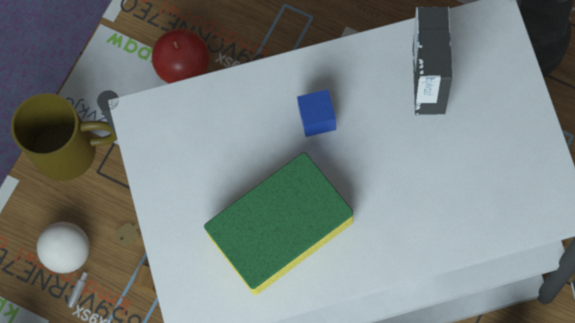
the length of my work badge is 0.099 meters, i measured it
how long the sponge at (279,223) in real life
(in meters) Maybe 0.11 meters.
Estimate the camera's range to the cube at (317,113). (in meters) About 1.028 meters from the camera.
